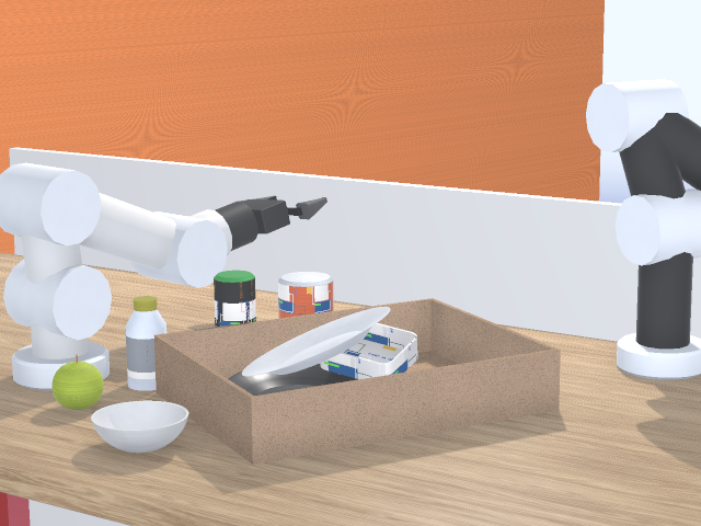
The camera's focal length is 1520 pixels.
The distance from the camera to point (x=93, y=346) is 1.99 m.
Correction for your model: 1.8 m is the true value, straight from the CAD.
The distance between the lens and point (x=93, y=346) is 1.8 m.
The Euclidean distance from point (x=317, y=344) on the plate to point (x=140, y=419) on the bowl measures 0.23 m.
